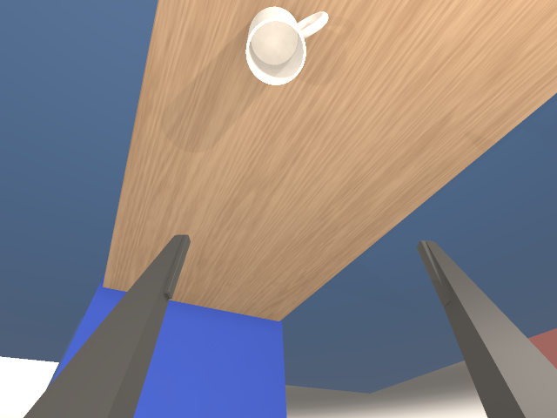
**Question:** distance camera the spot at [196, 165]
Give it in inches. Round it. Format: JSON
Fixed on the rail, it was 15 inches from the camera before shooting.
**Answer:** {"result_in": 15}

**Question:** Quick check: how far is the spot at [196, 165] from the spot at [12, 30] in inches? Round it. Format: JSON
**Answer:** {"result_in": 31}

